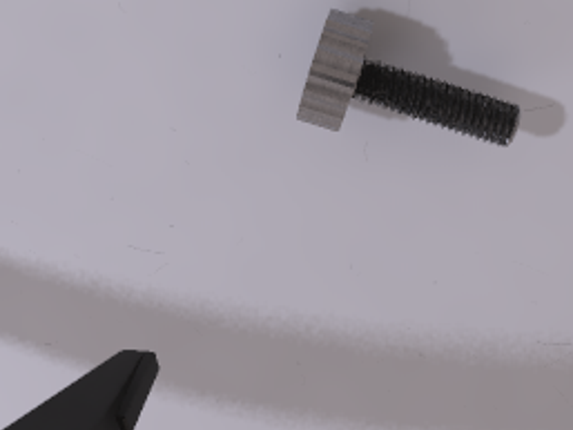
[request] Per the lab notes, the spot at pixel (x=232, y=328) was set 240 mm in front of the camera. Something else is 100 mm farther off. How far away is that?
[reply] That comes to 340 mm.
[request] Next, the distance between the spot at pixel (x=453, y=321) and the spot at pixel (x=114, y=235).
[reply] 116 mm
